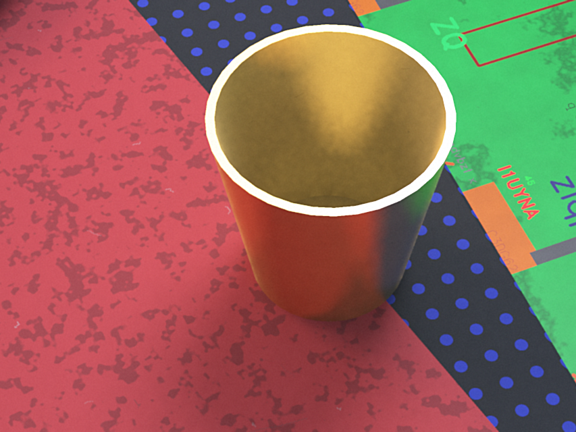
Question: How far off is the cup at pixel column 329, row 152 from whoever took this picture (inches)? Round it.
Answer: 23 inches

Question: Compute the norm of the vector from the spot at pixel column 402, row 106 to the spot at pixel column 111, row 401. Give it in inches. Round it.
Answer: 6 inches

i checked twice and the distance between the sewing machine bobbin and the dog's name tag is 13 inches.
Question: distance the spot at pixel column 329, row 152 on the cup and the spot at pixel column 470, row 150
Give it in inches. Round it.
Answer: 38 inches

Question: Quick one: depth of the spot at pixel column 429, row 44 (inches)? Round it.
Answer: 64 inches

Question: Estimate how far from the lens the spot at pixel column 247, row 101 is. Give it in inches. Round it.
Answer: 21 inches

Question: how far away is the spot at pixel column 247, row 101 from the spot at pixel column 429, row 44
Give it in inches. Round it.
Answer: 44 inches

